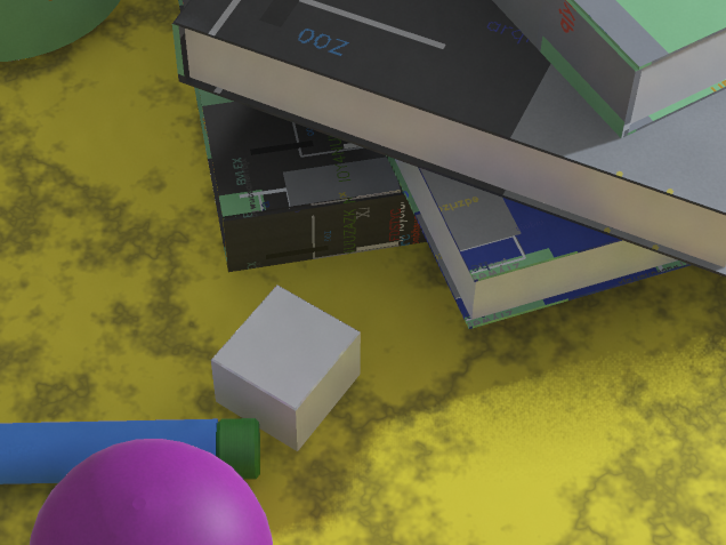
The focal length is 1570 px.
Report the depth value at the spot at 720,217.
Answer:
That's 15 inches.
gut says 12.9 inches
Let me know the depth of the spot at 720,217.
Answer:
The spot at 720,217 sits about 15 inches away.
